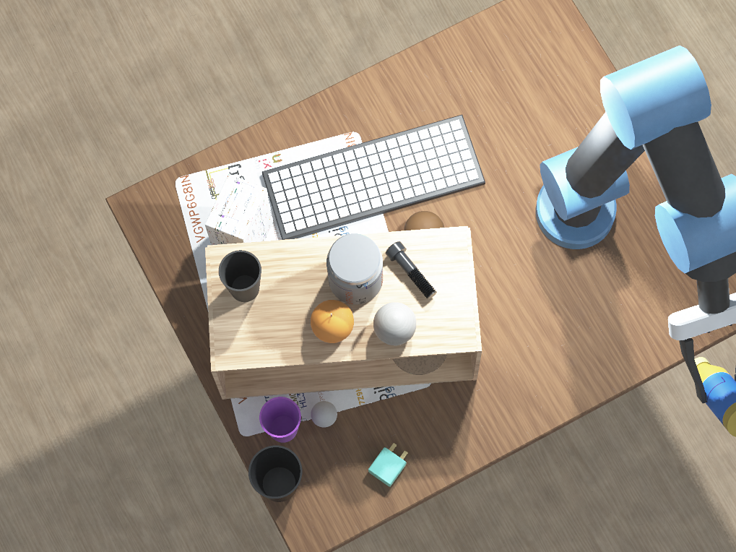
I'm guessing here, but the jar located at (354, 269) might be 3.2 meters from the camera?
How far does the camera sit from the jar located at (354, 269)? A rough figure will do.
2.7 meters
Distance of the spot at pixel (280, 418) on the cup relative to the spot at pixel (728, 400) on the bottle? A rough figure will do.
0.8 meters
